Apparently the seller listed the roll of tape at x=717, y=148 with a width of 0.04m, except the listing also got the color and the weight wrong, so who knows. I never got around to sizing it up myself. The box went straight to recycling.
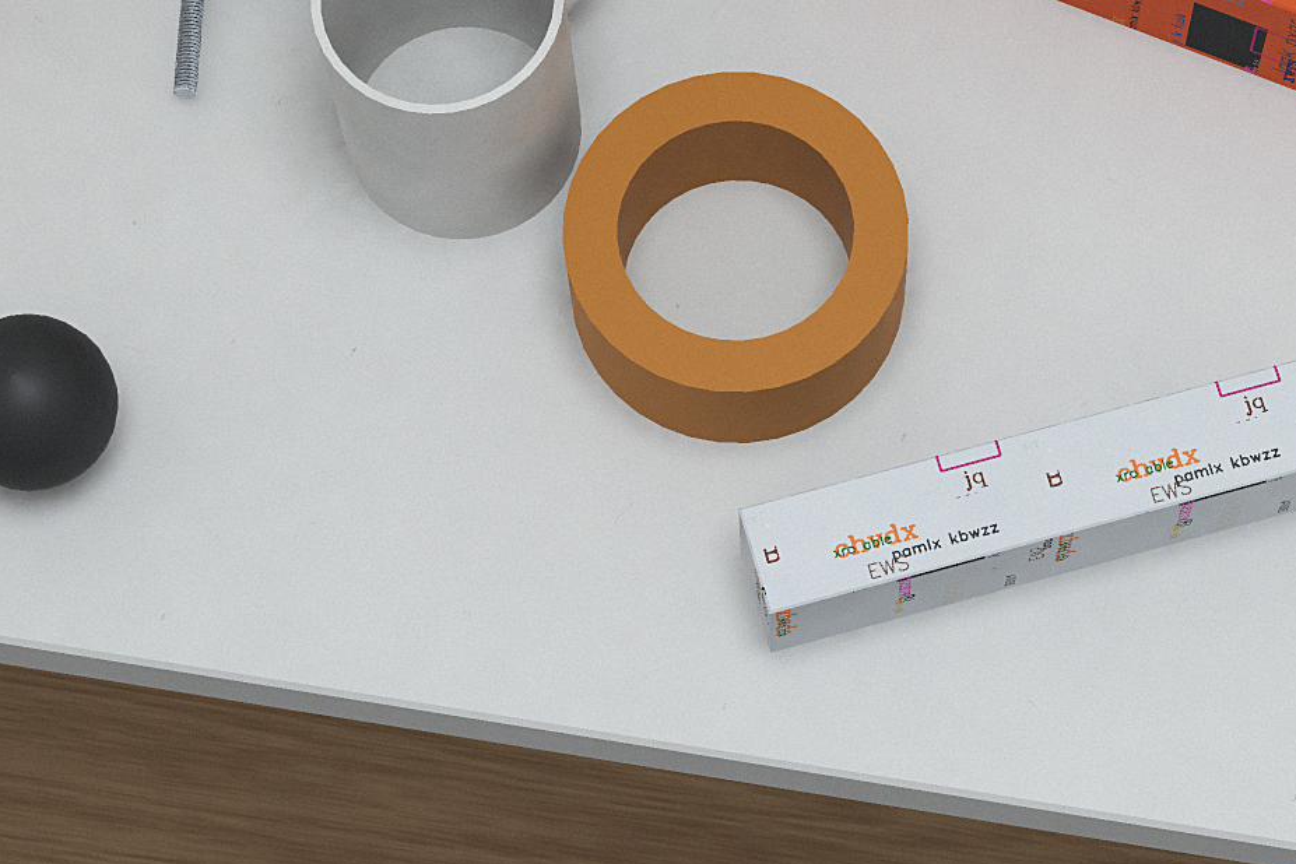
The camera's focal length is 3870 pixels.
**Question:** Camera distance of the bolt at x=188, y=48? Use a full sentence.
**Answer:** The bolt at x=188, y=48 is at a depth of 1.3m.

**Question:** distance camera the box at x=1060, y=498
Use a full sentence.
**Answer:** The camera sees the box at x=1060, y=498 at a depth of 1.22m.

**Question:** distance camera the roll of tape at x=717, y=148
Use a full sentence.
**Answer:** The roll of tape at x=717, y=148 is at a depth of 1.27m.

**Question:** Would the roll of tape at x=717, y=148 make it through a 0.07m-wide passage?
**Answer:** no

